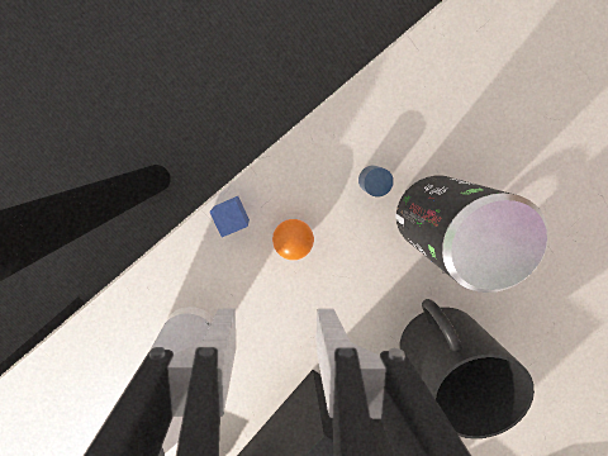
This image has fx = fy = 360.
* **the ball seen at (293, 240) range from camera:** 12.9 inches
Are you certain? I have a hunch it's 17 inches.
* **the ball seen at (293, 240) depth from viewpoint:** 12.9 inches
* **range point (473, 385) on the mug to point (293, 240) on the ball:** 9.9 inches
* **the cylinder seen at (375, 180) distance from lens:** 13.3 inches
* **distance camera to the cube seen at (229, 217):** 13 inches
